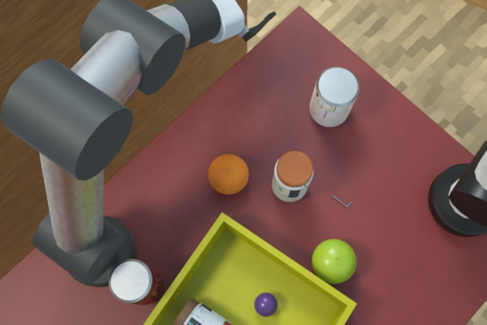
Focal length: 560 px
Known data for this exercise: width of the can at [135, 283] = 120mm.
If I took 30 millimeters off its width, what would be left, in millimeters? 90 millimeters
